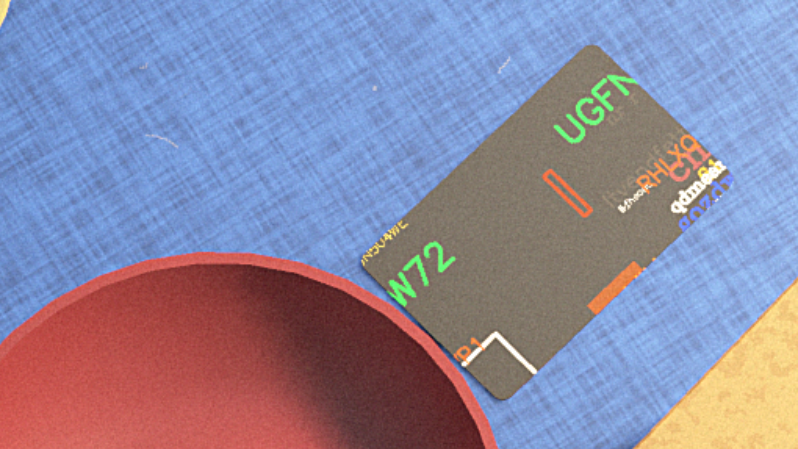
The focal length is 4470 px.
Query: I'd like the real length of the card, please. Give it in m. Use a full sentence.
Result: The true length of the card, not its pixel size, is 0.086 m.
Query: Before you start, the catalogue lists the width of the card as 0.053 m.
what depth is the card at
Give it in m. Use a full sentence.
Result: Measured from the camera, the card is 1.153 m away.
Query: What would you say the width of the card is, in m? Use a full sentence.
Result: Measured across, the card comes to 0.053 m.
